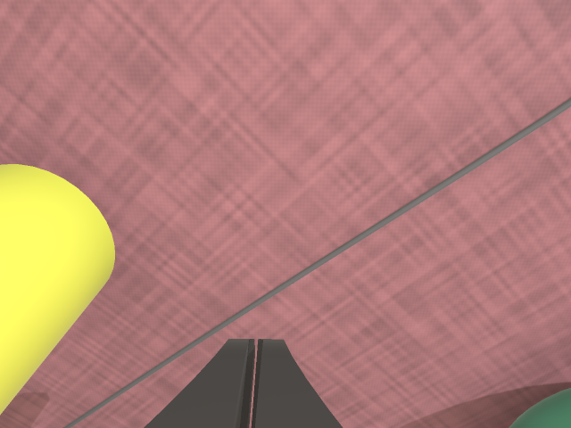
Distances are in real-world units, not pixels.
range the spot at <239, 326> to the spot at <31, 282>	111 millimetres
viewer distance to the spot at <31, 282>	125 millimetres
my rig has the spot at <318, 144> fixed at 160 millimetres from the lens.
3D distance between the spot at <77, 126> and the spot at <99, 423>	208 millimetres
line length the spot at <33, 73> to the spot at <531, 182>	229 millimetres
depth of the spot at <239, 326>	204 millimetres
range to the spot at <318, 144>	160 millimetres
